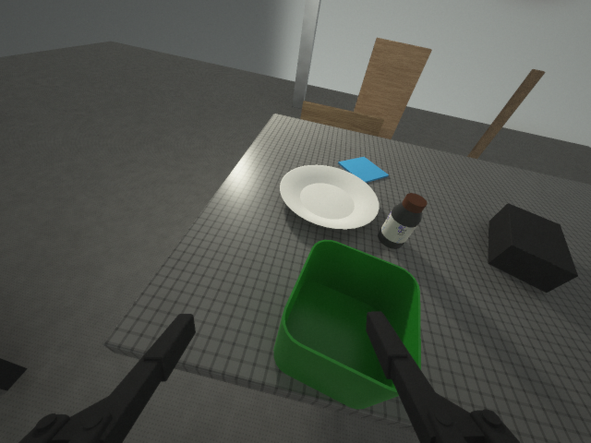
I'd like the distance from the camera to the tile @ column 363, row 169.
around 0.536 meters
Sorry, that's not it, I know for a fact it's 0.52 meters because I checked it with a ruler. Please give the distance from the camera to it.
0.52 meters
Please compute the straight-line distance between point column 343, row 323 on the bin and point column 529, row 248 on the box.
around 0.309 meters
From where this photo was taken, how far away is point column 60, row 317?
around 0.976 meters
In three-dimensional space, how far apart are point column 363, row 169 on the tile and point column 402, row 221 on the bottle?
around 0.227 meters
